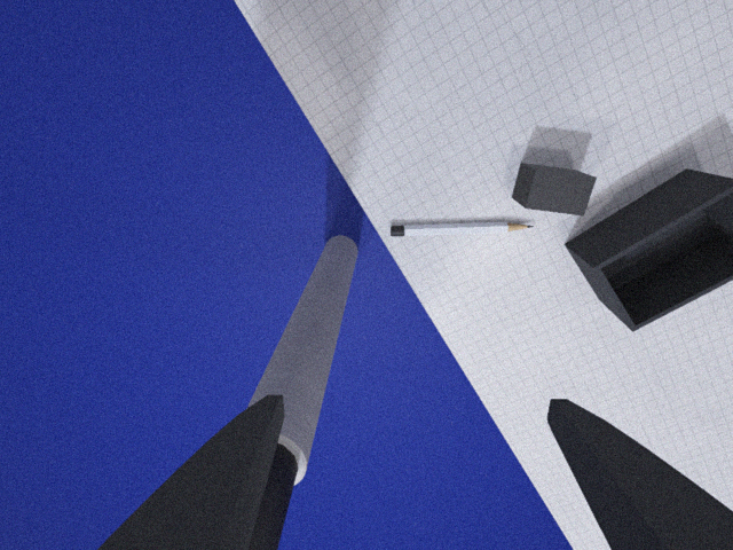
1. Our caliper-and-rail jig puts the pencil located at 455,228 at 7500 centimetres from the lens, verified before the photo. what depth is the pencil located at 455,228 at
7500 centimetres can't be right. It looks like about 33.3 centimetres.
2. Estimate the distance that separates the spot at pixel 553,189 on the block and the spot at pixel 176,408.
138.8 centimetres
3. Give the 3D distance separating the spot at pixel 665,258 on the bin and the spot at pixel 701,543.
33.5 centimetres
